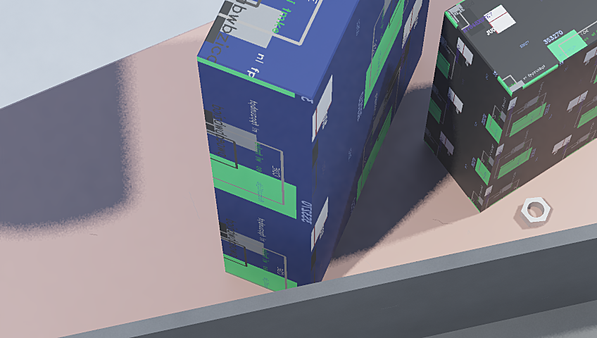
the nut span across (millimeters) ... 16
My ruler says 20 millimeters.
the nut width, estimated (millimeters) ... 20
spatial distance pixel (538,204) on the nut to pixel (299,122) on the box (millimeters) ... 375
